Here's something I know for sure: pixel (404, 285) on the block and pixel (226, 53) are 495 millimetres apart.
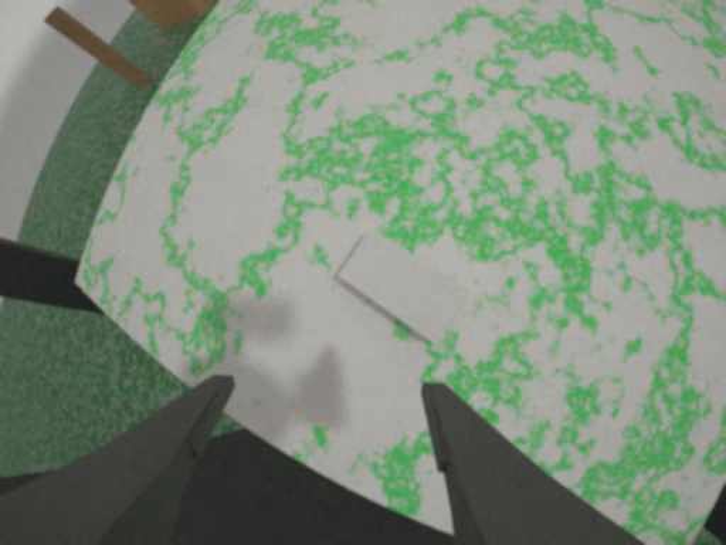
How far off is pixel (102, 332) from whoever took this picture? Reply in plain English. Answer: The depth is 2193 millimetres.
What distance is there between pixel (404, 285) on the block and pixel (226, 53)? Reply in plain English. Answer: 495 millimetres
